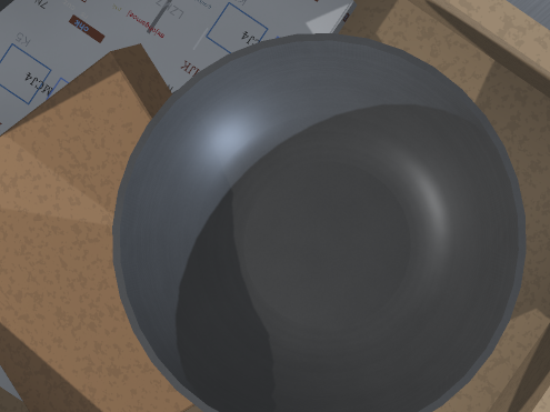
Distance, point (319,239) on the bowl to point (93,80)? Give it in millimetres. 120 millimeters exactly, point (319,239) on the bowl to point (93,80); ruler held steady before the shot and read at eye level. 120 millimeters
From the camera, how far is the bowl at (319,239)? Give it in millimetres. Roughly 825 millimeters
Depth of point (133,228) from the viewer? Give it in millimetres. Roughly 801 millimeters
